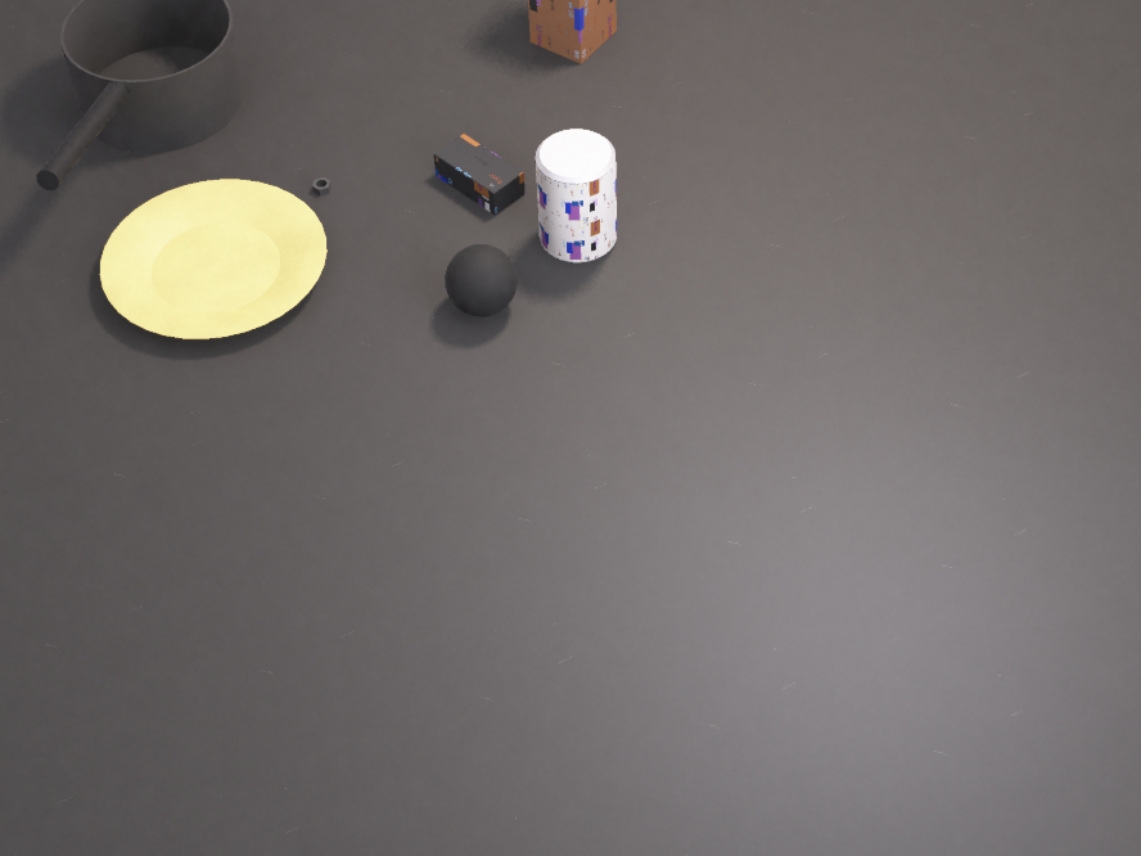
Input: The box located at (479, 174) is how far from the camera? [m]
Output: Approximately 2.07 meters.
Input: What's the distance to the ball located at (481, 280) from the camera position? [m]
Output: Approximately 1.93 meters.
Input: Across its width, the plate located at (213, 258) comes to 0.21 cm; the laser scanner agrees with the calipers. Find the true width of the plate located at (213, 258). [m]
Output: About 0.21 meters, going by the photo. Is 0.21 cm a typo?
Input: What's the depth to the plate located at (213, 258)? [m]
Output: Approximately 2.03 meters.
